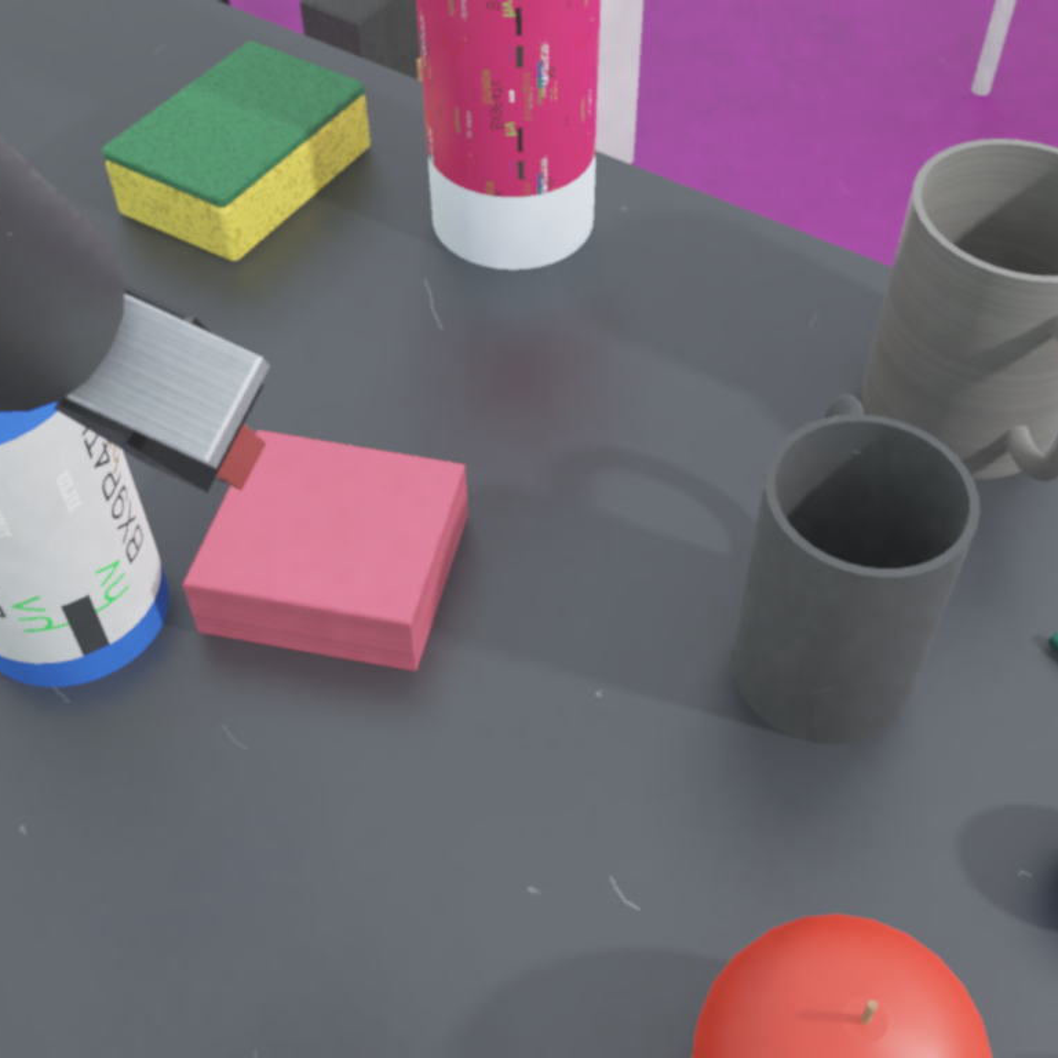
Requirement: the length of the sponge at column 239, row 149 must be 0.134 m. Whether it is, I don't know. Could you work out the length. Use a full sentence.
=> Along its longest axis, the sponge at column 239, row 149 measures 0.118 m.
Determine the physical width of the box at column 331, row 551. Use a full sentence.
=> The span of the box at column 331, row 551 from edge to edge is 0.085 m.
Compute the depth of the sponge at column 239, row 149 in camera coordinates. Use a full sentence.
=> The scene depth at the sponge at column 239, row 149 is 0.617 m.
